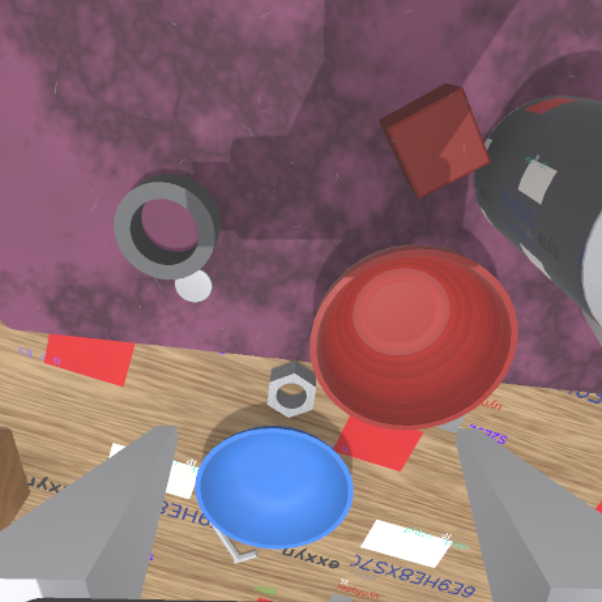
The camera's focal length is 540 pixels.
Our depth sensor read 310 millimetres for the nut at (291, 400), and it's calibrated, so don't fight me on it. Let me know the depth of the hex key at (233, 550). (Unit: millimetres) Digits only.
363

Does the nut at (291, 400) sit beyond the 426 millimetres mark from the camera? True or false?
false

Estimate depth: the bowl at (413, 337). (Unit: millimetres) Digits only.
293

